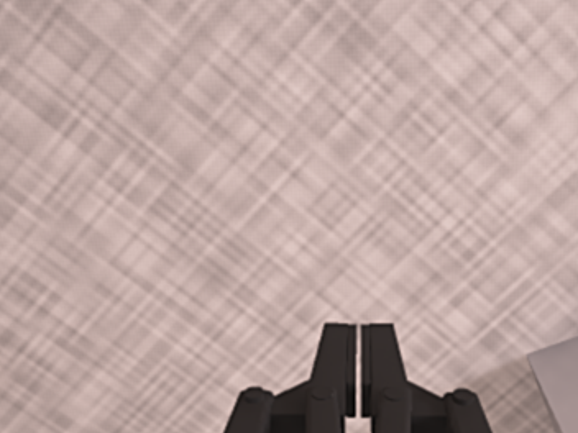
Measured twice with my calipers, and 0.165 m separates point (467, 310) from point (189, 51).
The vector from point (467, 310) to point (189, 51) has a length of 0.165 m.
